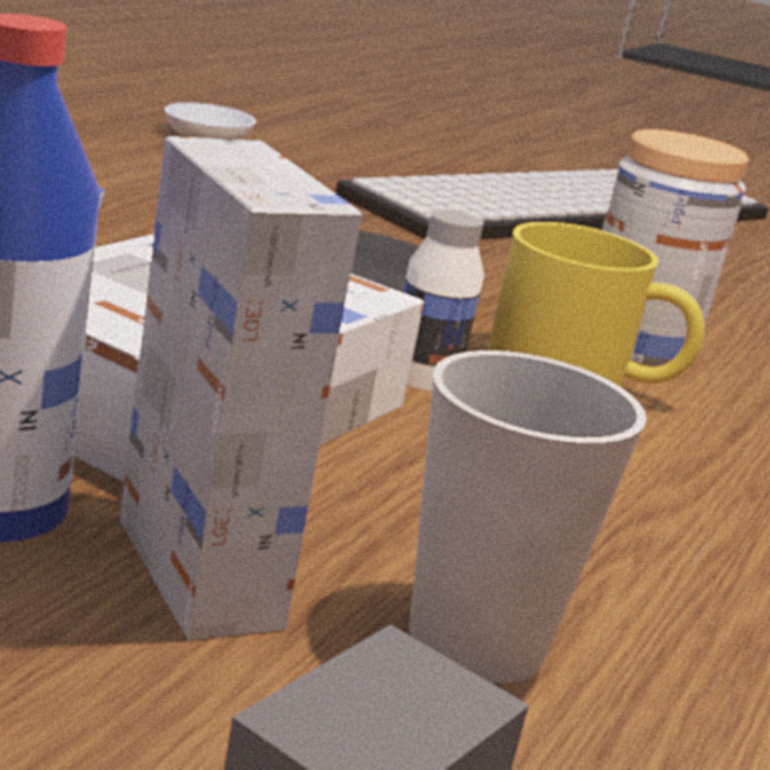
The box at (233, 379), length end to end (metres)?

0.193

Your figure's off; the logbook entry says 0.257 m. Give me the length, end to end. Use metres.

0.257

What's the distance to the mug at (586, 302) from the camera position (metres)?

1.014

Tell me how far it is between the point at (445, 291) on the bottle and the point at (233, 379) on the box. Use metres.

0.417

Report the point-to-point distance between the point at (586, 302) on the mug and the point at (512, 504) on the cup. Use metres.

0.41

